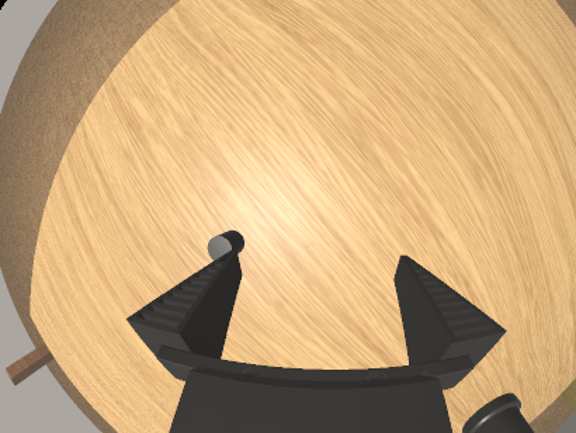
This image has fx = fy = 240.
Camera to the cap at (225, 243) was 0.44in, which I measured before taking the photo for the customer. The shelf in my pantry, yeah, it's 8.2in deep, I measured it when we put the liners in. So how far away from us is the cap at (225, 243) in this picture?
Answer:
0.44in can't be right. It looks like about 5.8in.
